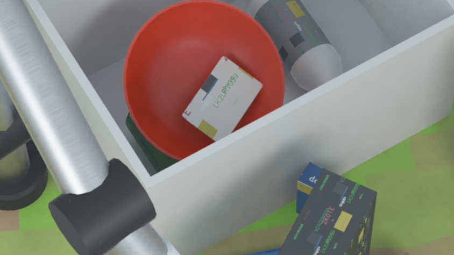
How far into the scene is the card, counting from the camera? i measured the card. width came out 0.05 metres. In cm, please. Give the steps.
Real span ≈ 5.0 cm (from the question)
Endpoints: (201, 86), (243, 114)
Apparent span = sqrt((243 - 201)^2 + (114 - 86)^2) = 50 px
Focal length ≈ 2000 px
Depth = focal length * real span / apparent span = 2000 * 5.0 / 50 = 200.0 cm
